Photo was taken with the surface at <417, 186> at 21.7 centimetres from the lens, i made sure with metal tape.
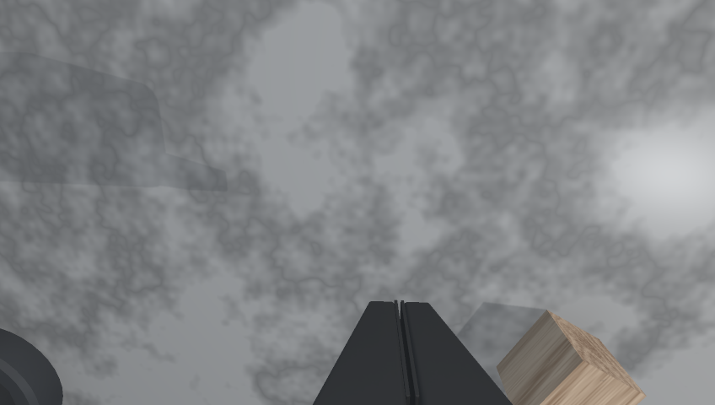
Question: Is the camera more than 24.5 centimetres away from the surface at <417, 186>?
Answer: No.

